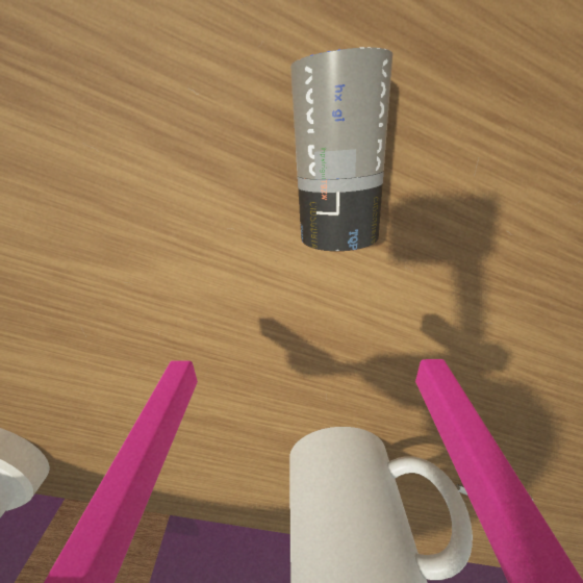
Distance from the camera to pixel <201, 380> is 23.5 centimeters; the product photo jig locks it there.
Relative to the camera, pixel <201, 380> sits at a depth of 23.5 centimeters.
